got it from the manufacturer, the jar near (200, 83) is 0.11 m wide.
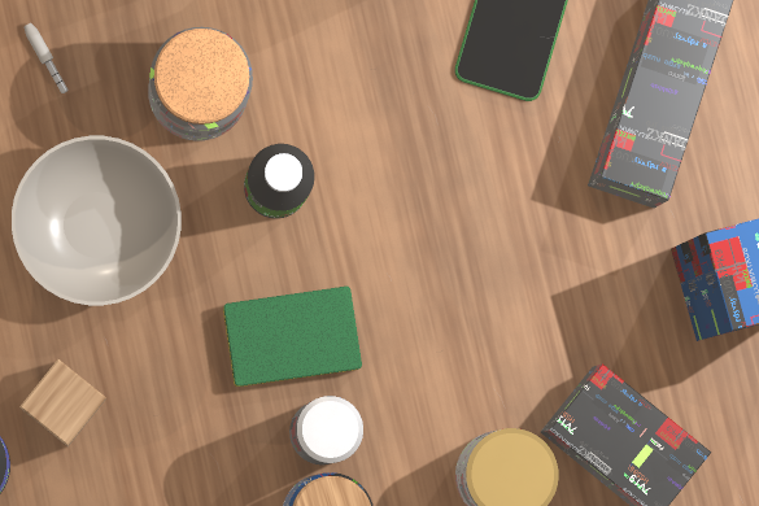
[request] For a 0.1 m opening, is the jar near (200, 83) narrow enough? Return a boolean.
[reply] false
